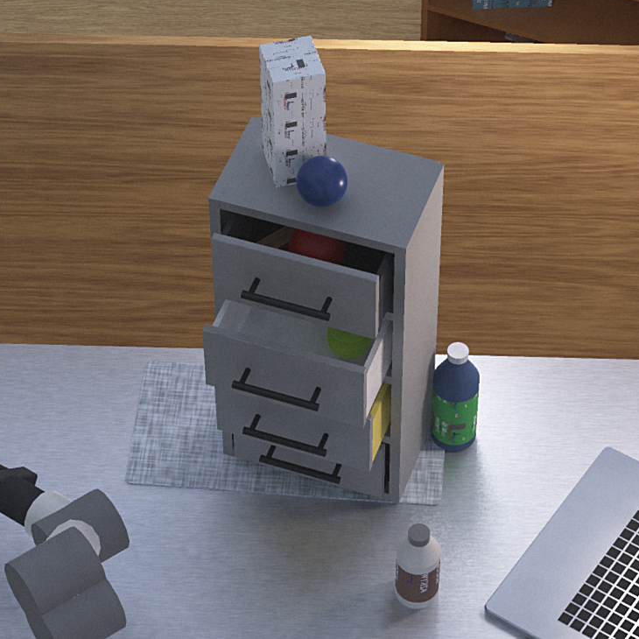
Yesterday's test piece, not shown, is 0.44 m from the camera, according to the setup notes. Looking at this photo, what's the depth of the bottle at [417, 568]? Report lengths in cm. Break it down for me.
Real size ≈ 6.0 cm
Opposite edges: (396, 566), (439, 566)
Size in the image = 439 − 396 = 43 px
Focal length ≈ 2430 px
Depth = focal length × real size / size in the image = 2430 × 6.0 / 43 = 339.1 cm
